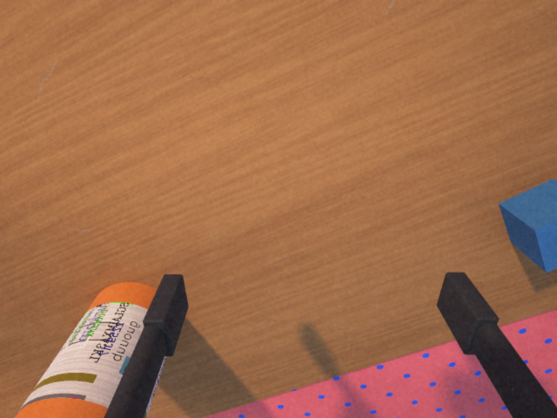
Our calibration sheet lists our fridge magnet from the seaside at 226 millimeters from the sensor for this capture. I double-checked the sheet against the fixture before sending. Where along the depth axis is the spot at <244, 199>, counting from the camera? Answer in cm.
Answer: Close to 15.6 cm.
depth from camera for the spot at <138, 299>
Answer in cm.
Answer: About 16.8 cm.
